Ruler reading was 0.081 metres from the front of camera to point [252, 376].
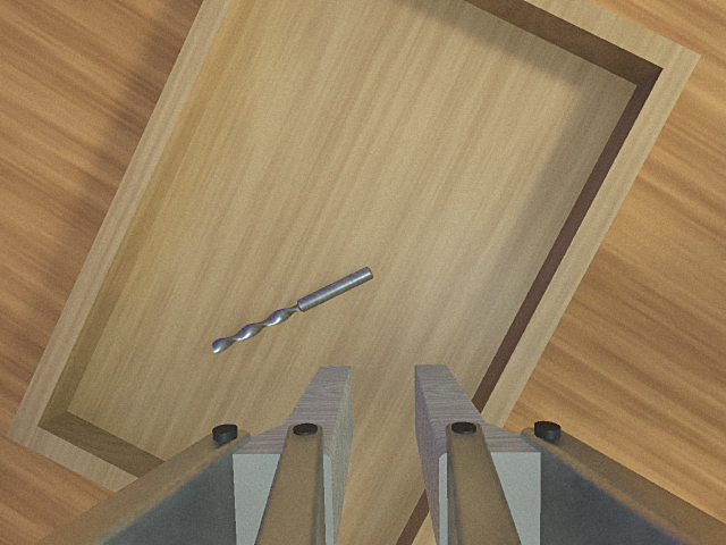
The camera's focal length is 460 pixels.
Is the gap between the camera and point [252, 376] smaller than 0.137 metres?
Yes.

